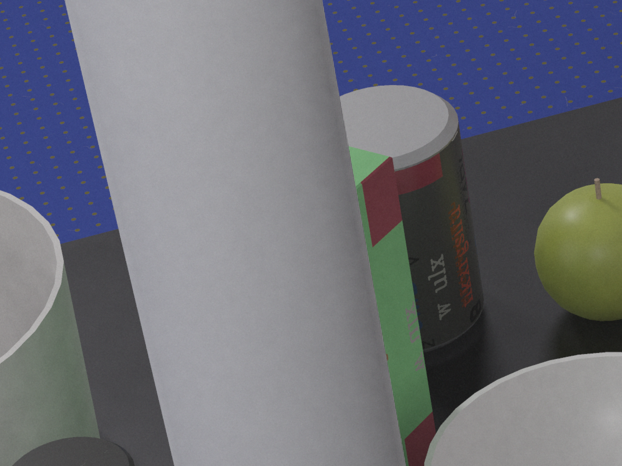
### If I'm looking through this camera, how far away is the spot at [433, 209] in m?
1.311

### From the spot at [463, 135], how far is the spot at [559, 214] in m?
1.94

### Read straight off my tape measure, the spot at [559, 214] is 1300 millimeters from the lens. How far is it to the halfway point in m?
0.65

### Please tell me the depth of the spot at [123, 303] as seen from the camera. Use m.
1.392

